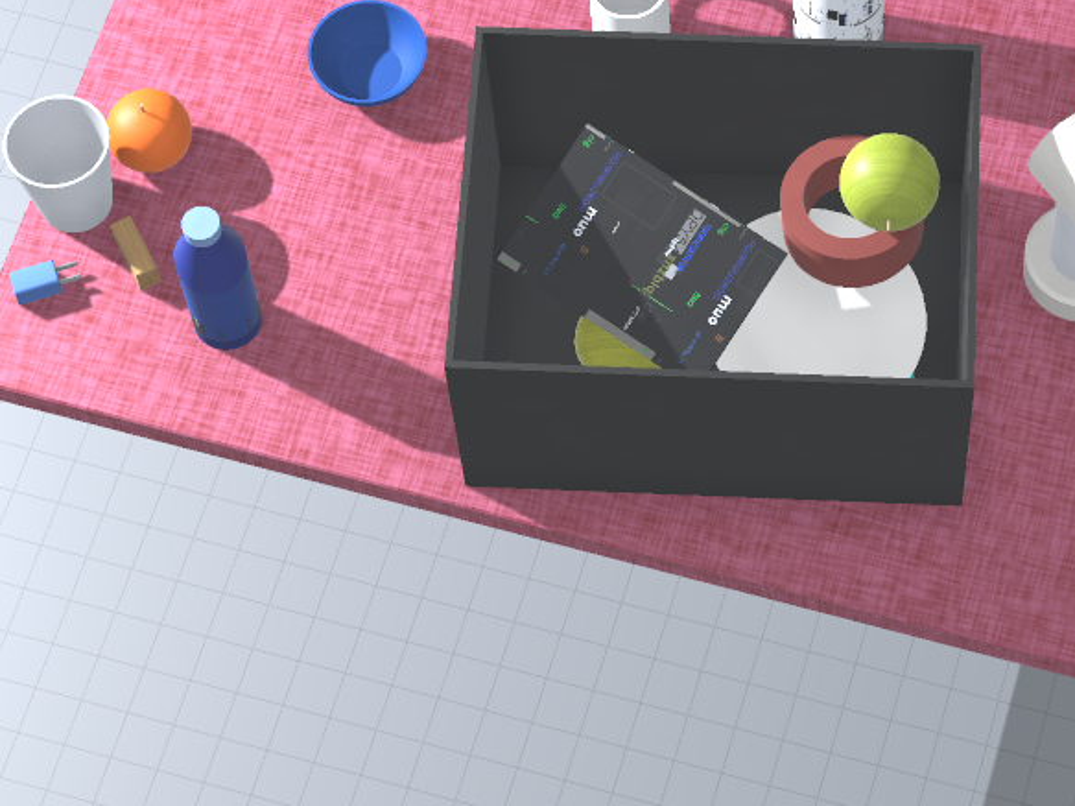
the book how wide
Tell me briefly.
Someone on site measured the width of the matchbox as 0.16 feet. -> Around 0.4 feet across.
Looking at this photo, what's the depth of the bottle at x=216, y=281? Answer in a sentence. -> I'd say 9.9 feet.
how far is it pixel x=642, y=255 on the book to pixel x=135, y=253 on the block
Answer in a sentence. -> My estimate is 1.5 feet.
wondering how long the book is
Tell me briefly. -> 0.6 feet.
